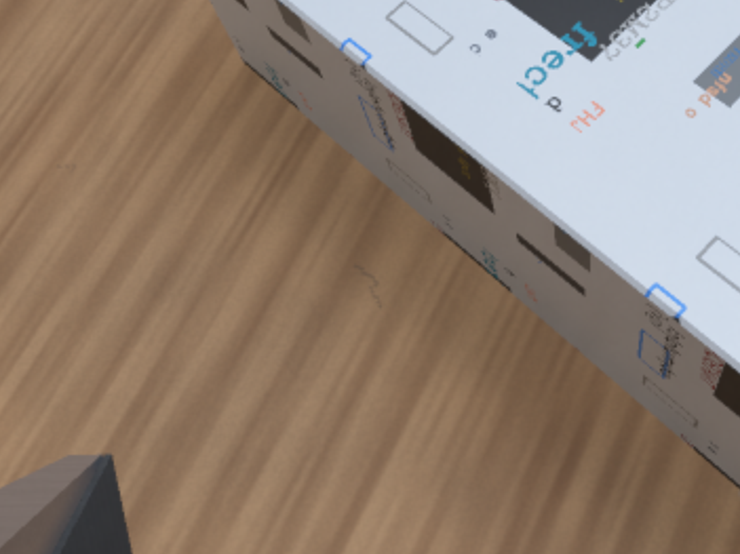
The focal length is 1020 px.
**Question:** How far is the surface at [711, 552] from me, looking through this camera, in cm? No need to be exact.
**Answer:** approximately 18 centimeters

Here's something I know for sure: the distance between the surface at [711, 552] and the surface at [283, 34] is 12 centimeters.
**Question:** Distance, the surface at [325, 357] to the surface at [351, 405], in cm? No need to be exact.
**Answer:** approximately 1 centimeter

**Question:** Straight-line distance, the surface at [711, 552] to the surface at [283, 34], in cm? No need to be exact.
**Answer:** 12 centimeters

